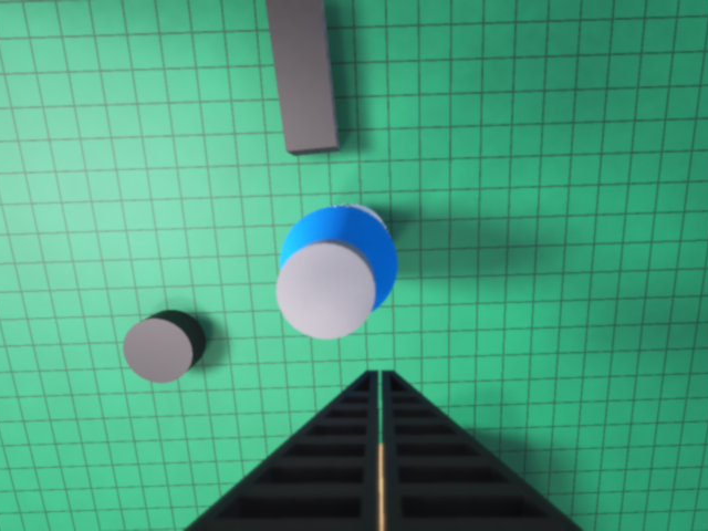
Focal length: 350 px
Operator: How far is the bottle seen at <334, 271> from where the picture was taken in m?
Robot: 0.106
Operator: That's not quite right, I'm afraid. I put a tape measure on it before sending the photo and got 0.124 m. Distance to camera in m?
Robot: 0.124
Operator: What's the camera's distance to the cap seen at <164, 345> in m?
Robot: 0.292
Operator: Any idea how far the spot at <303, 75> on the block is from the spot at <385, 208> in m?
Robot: 0.112
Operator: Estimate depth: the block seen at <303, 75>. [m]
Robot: 0.246
